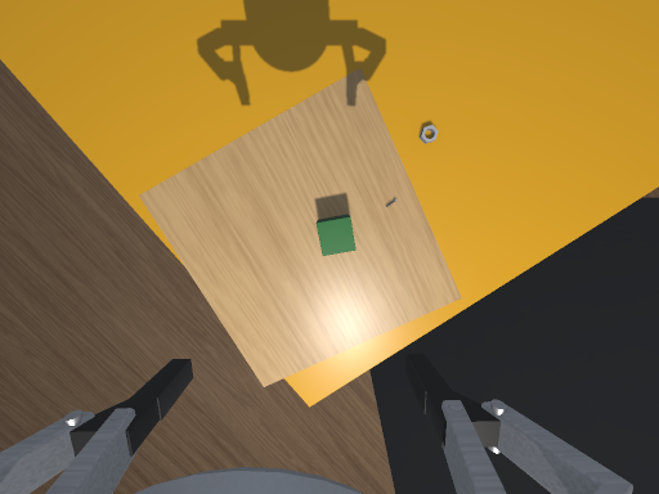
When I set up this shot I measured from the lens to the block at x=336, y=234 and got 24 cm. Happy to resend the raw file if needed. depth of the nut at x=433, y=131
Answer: 24.7 cm
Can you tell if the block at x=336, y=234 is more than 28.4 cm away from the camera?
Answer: No
